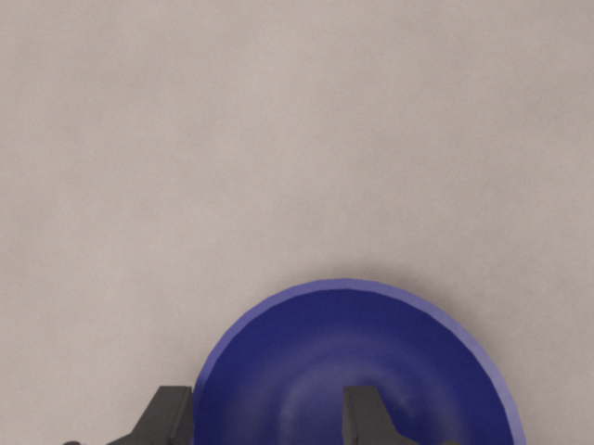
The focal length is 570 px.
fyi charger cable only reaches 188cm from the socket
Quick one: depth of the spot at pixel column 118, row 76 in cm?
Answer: 22.8cm, roughly.
